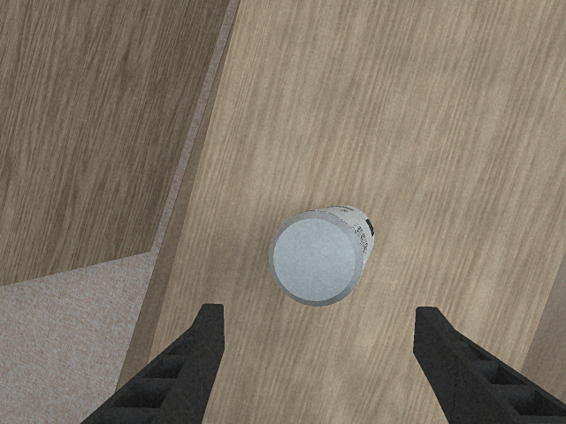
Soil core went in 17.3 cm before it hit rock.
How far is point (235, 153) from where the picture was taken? ~37.5 cm.
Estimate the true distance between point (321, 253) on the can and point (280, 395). ~21 cm.
